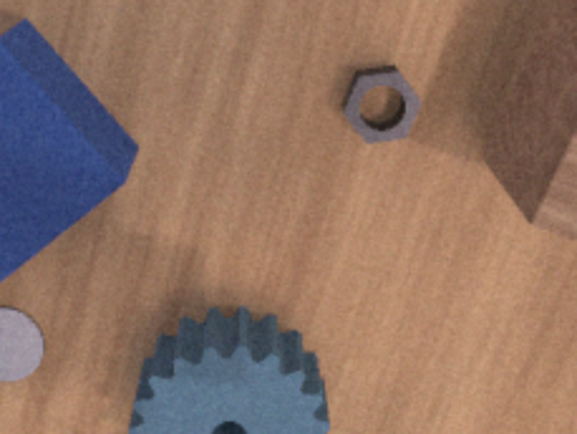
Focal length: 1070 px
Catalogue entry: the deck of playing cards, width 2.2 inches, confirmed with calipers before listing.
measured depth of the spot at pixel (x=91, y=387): 11 inches
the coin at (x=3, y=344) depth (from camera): 10.7 inches
